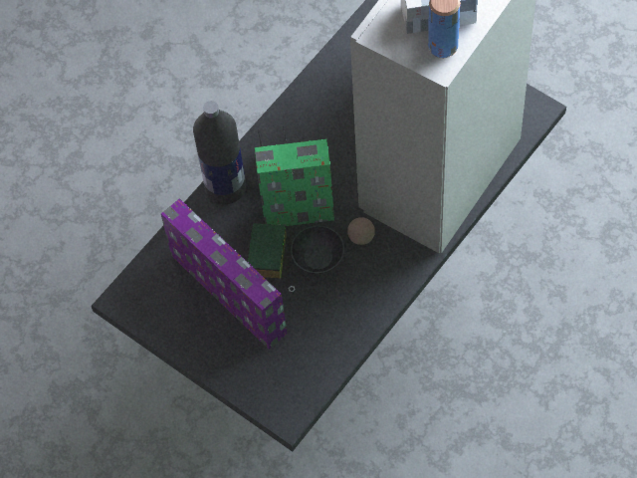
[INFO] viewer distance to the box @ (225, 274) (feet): 11
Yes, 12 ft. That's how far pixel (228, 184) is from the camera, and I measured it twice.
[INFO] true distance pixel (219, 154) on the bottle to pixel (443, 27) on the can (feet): 2
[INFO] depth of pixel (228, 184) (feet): 12
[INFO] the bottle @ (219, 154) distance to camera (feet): 12
